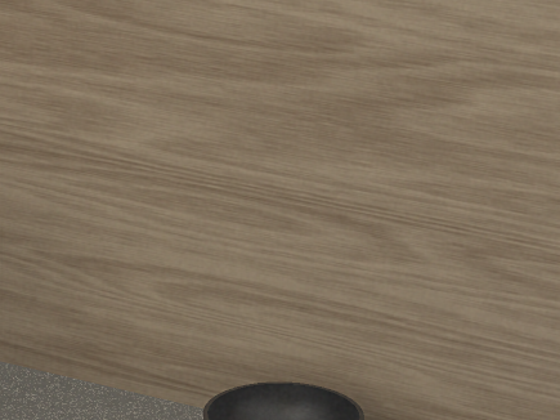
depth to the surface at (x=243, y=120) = 1.59 m
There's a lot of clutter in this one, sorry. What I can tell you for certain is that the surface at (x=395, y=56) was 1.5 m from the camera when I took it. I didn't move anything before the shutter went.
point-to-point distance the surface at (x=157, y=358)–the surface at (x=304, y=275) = 0.14 m
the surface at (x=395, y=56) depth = 1.5 m
